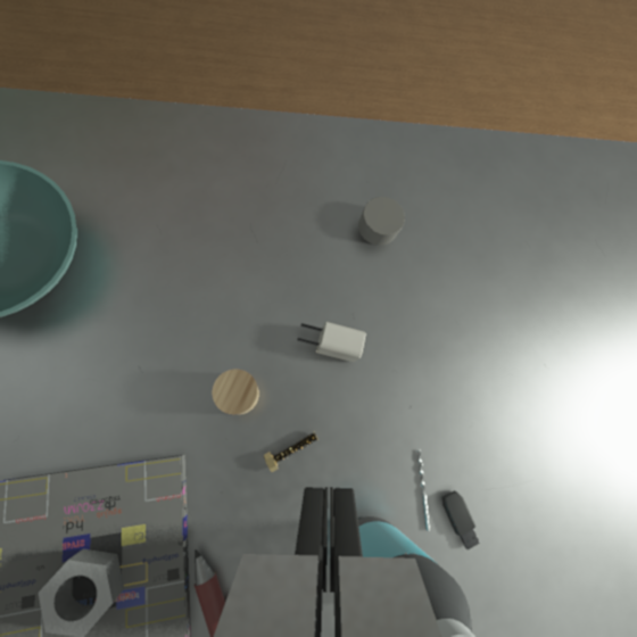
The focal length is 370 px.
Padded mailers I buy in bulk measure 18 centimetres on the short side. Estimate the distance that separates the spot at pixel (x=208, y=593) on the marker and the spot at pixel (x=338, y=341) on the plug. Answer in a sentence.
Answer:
My estimate is 20 centimetres.
